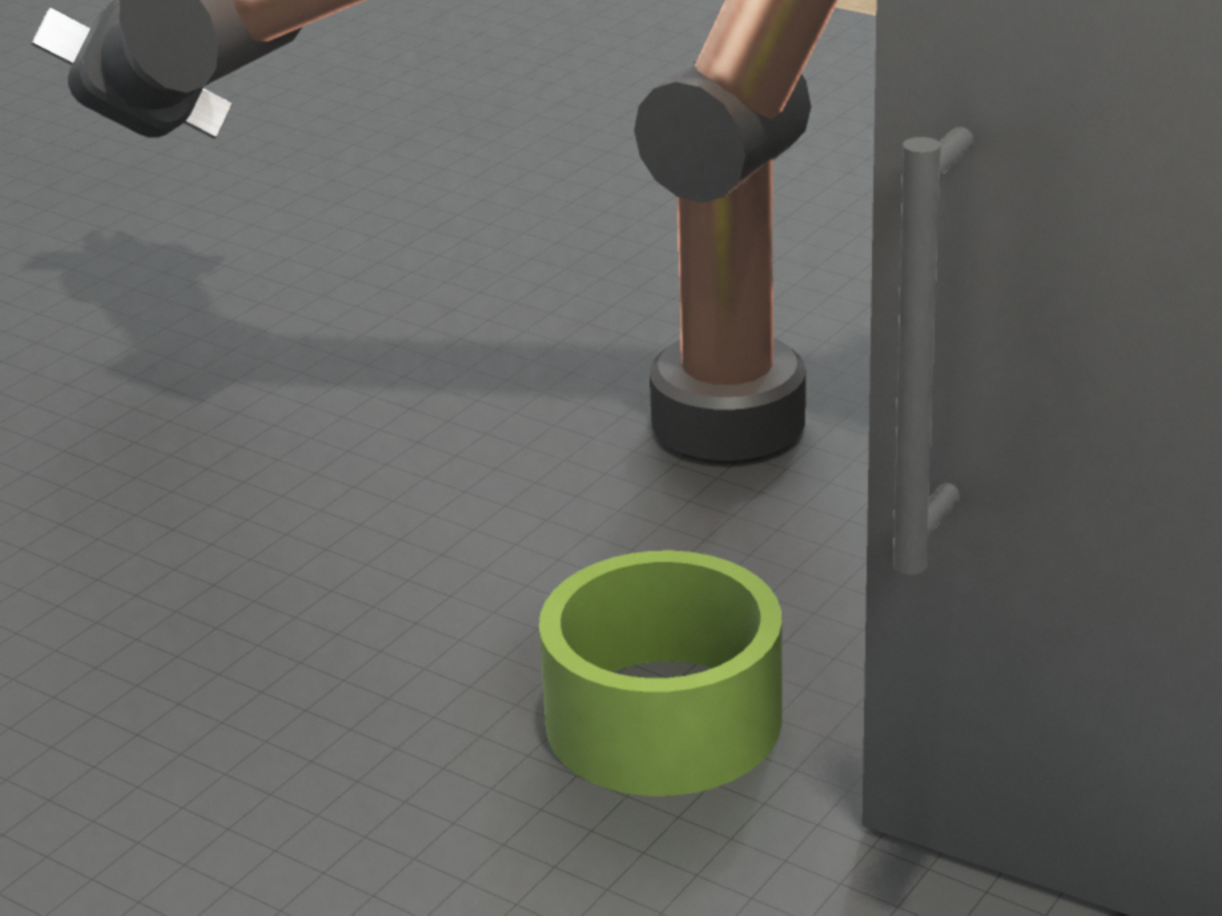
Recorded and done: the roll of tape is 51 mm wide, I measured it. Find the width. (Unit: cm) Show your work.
True size = 5.1 cm (as stated)
No estimate is needed, so the answer is 5.1 cm.
